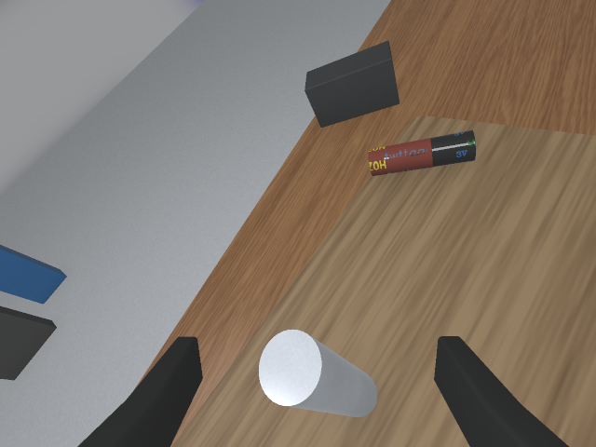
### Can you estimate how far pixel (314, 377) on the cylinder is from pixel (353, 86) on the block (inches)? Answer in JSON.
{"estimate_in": 9.6}

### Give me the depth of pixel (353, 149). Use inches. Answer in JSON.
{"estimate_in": 10.4}

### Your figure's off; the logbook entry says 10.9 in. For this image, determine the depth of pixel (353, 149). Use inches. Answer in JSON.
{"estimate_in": 10.9}

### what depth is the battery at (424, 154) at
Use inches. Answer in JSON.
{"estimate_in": 8.4}

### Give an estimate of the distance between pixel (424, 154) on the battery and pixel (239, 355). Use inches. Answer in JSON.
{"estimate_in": 7.8}

